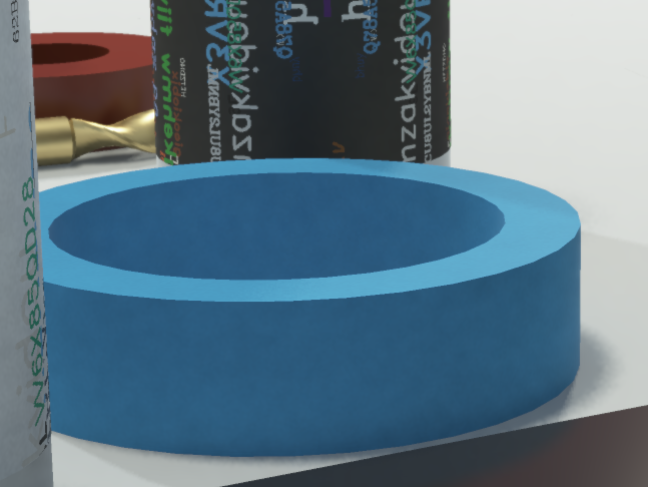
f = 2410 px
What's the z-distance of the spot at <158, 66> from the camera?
Roughly 49 cm.
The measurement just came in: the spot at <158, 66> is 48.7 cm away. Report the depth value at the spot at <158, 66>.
48.7 cm.
